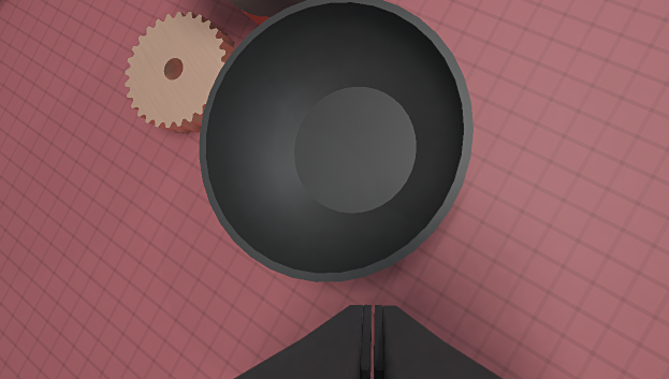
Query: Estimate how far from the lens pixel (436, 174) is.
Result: 15.5 cm
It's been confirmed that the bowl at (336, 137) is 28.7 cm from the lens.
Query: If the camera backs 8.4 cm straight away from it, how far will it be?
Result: 37.1 cm
